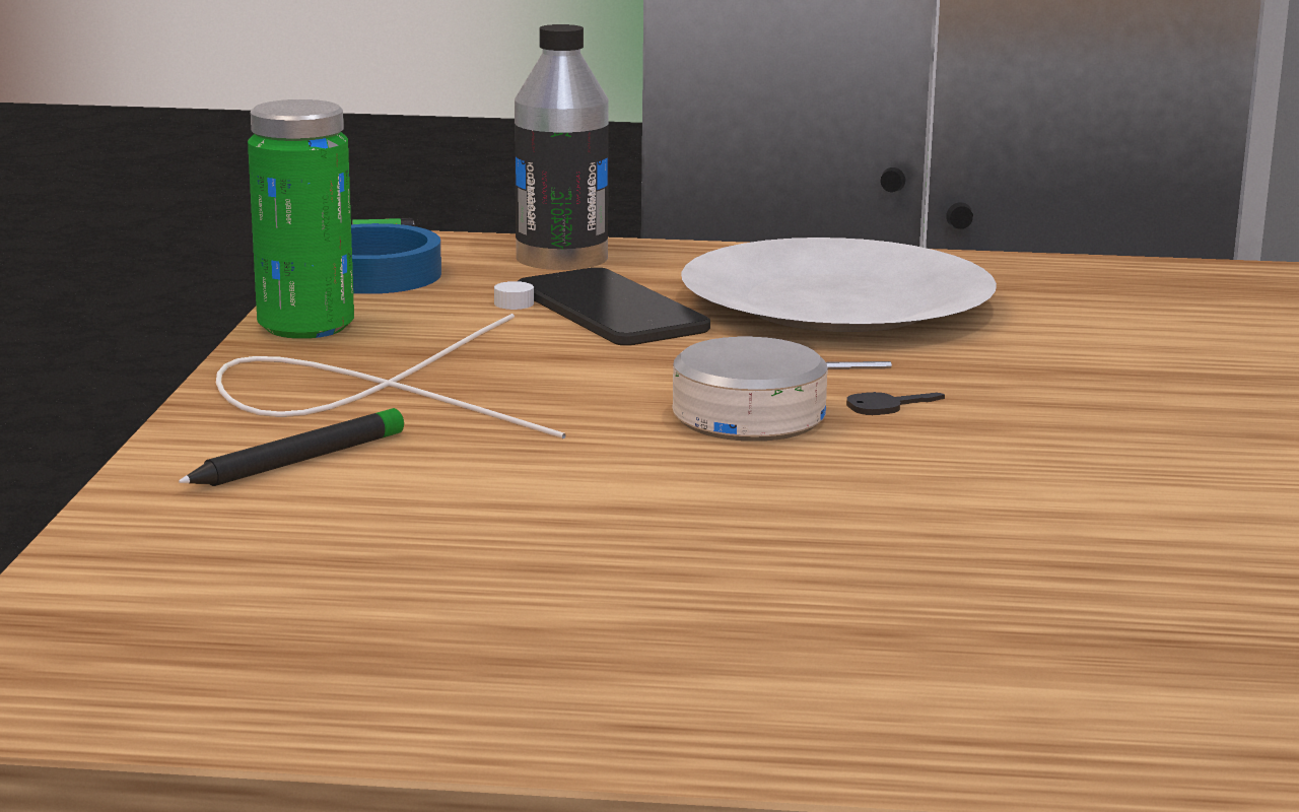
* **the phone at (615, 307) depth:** 4.4 ft
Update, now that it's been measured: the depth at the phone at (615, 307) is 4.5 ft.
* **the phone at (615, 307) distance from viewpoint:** 4.5 ft
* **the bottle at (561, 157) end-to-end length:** 0.6 ft
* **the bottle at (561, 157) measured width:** 0.2 ft
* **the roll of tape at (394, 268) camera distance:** 4.7 ft
